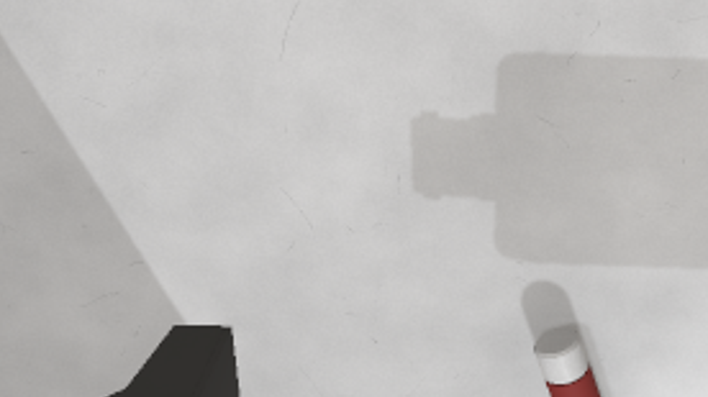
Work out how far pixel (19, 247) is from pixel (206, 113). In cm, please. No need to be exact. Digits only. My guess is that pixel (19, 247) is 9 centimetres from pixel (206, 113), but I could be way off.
8

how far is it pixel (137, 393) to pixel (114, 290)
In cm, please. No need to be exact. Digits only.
16

